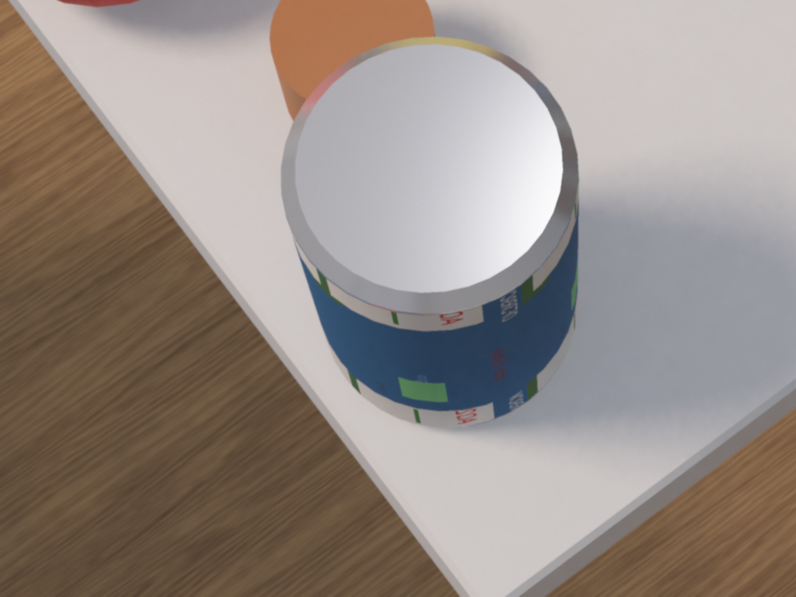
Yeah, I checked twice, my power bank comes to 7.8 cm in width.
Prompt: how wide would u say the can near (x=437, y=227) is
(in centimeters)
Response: Approximately 7.2 cm

